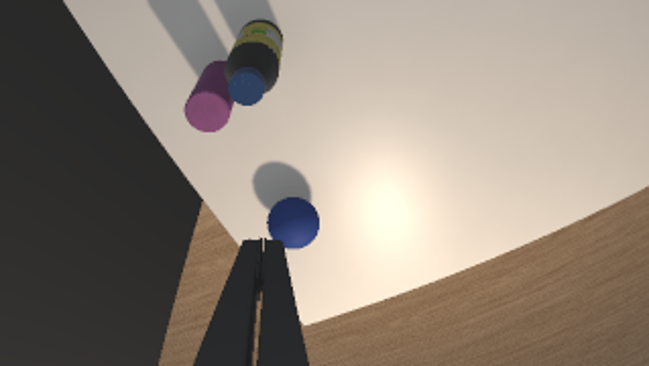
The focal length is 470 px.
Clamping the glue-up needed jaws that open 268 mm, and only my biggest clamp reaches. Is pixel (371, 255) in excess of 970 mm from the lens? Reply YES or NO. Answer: NO.
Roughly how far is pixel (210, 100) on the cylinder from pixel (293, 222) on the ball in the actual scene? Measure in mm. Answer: About 192 mm.
